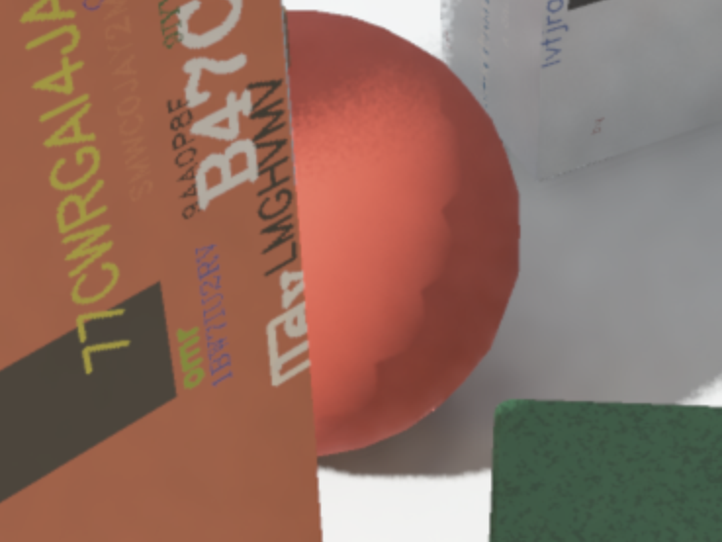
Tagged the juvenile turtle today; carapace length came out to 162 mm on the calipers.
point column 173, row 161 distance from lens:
173 mm
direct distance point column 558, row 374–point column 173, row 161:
173 mm
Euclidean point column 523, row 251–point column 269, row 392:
165 mm
